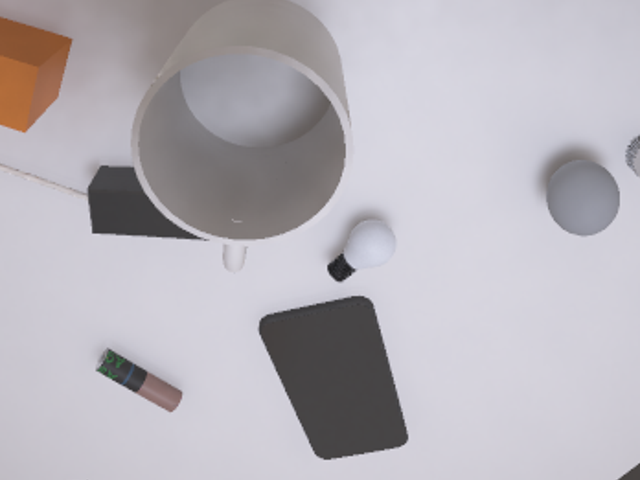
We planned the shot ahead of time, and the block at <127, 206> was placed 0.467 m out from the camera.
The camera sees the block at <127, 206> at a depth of 0.467 m.
